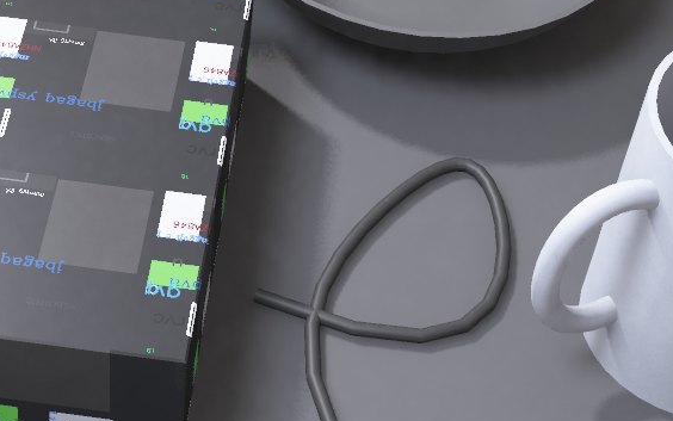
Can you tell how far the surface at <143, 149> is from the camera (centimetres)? about 61.6 cm
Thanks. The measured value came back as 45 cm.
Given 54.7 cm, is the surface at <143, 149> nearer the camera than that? yes
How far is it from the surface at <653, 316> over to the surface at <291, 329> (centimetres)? about 9.5 cm
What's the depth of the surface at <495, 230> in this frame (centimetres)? about 49.5 cm
